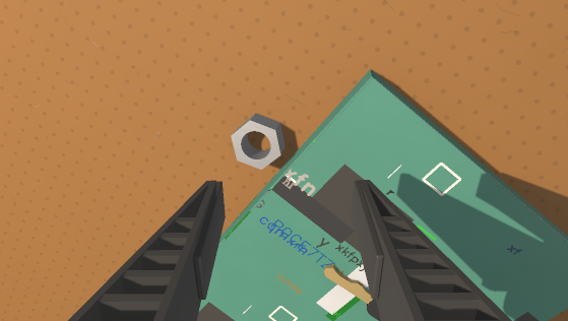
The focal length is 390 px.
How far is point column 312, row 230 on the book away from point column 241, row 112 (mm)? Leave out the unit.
78

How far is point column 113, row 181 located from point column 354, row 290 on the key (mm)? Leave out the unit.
167

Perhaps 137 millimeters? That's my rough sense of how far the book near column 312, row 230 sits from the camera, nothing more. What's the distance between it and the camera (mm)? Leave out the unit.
221

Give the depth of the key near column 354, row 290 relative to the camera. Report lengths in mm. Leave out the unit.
229

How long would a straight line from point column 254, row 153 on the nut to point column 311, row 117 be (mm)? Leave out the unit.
39

